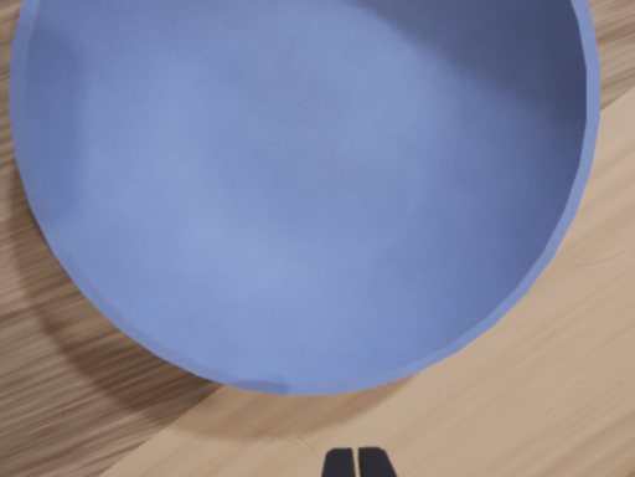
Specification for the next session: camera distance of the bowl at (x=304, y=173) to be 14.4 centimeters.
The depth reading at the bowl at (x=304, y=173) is 14.9 centimeters.
